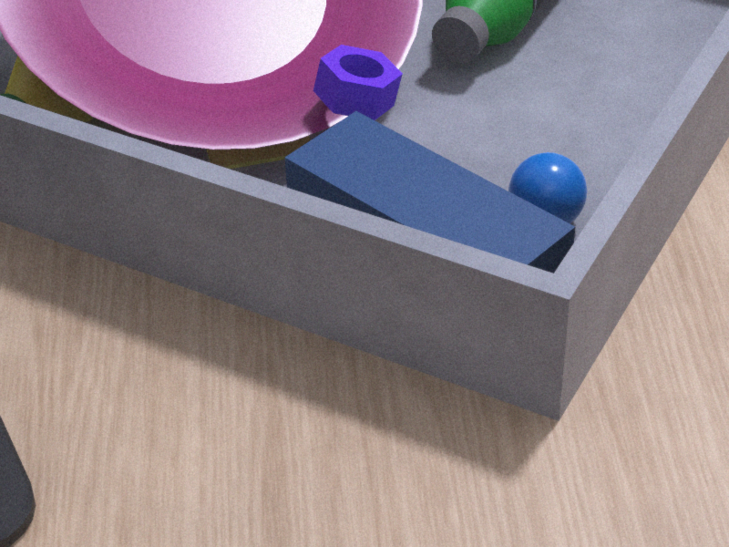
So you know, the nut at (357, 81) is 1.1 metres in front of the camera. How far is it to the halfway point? 0.55 metres.
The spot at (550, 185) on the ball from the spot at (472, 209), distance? 0.068 metres.
